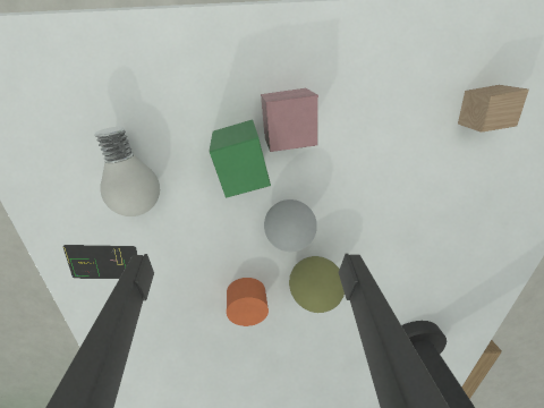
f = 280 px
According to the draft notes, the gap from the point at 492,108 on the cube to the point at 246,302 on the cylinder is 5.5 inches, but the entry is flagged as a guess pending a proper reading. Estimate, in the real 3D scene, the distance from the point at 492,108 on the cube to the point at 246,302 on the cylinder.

12.5 inches.

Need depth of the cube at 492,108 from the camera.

10.6 inches.

